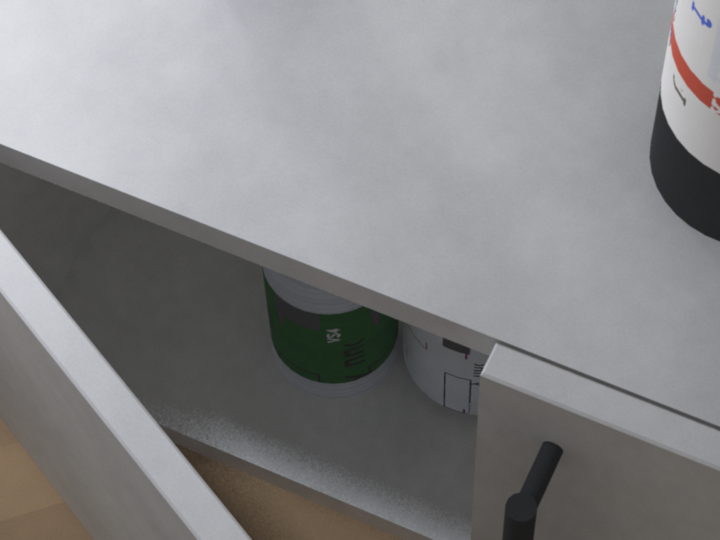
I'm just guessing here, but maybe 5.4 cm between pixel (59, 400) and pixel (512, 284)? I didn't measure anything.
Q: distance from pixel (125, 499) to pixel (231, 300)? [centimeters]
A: 20.5
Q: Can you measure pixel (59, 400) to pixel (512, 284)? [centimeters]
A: 17.3
